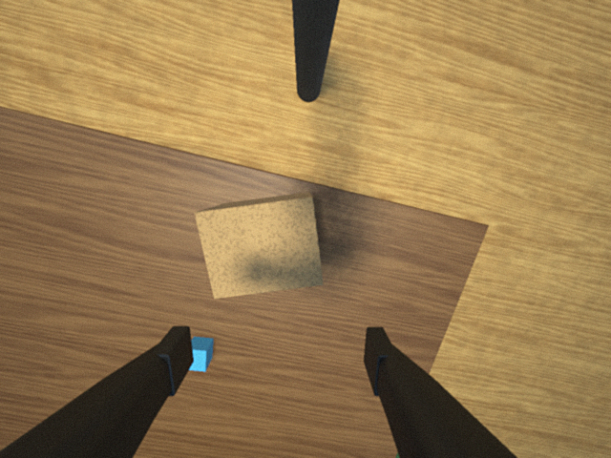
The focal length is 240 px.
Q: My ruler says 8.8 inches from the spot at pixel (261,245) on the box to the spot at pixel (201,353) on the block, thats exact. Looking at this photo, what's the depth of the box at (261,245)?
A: ~9.6 inches
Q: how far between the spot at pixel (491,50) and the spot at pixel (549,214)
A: ~27.9 inches
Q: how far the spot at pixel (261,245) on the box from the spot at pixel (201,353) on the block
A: 8.8 inches
